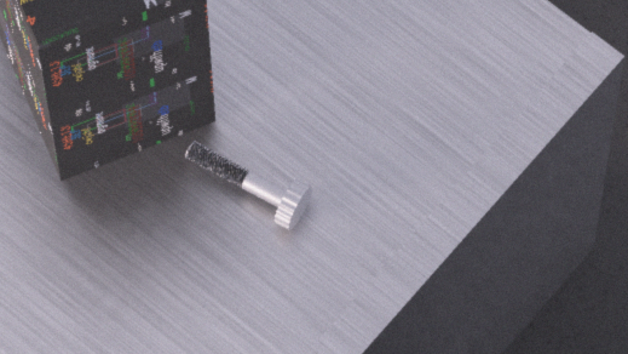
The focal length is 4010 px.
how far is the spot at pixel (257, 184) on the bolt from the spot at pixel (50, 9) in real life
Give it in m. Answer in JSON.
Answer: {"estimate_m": 0.14}
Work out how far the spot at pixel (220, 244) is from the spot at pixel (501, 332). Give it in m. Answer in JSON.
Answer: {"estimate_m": 0.21}
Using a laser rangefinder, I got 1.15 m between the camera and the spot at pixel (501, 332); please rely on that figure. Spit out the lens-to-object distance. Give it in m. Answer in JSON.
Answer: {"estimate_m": 1.15}
